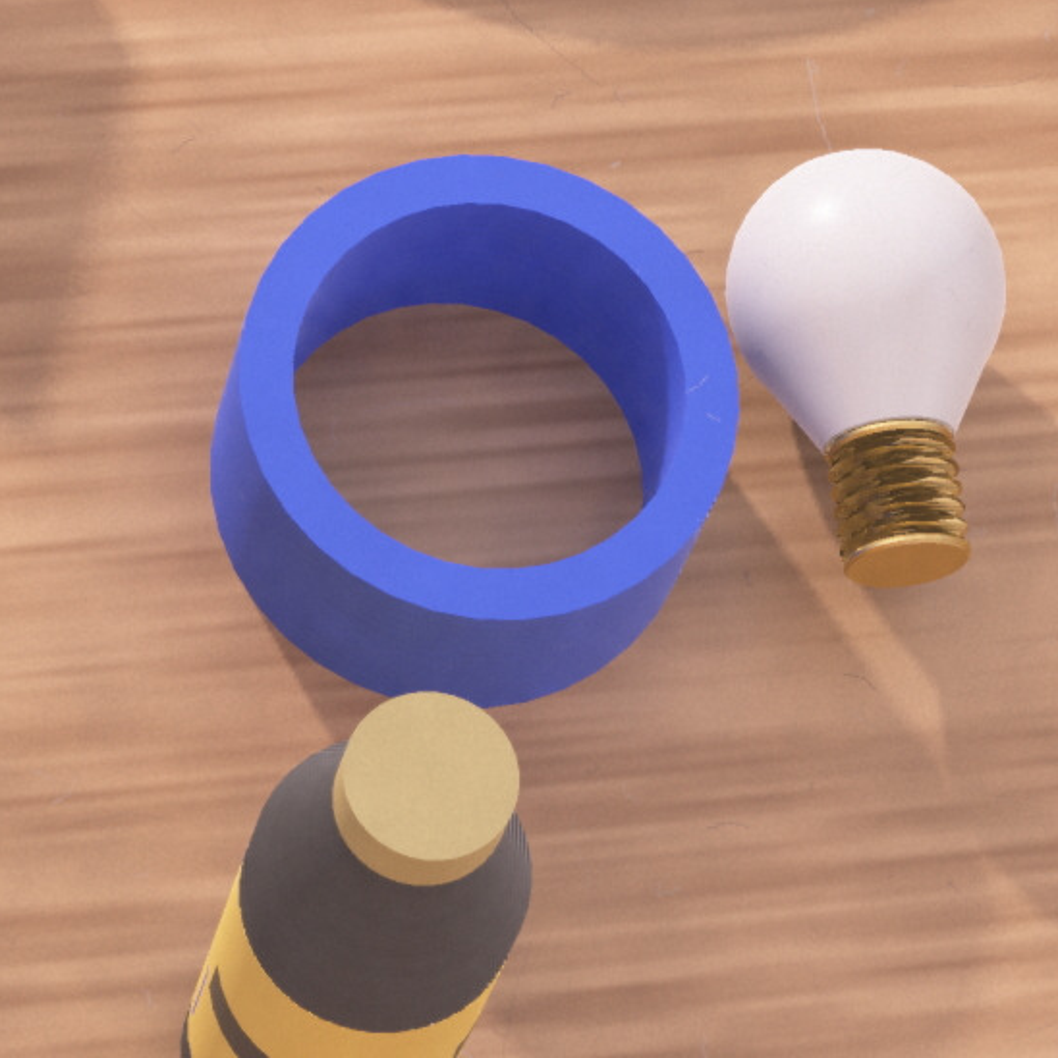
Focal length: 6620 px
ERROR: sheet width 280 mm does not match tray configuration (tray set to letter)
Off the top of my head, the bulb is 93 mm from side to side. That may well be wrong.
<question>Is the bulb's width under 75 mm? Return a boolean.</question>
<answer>true</answer>
